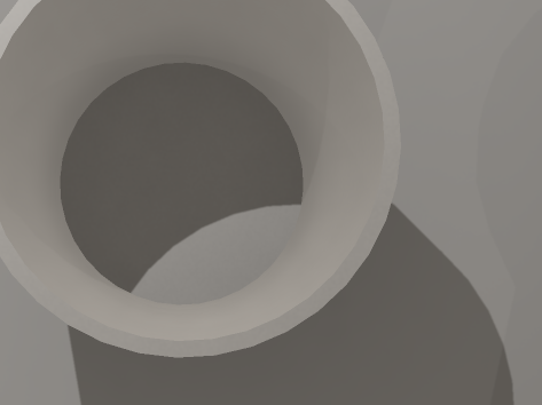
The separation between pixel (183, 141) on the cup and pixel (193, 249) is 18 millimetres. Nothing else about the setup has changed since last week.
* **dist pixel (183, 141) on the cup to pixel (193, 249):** 18 millimetres
